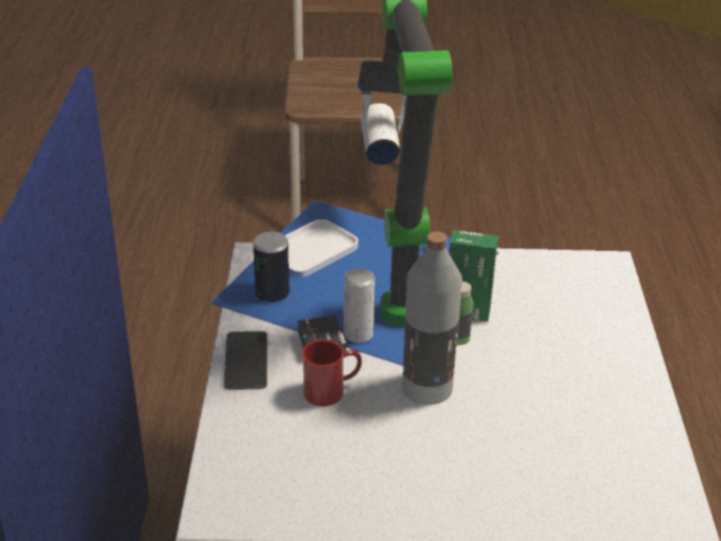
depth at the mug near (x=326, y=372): 1.84 m
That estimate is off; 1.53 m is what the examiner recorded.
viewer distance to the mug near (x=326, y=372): 1.53 m
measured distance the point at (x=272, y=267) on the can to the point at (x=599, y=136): 2.07 m
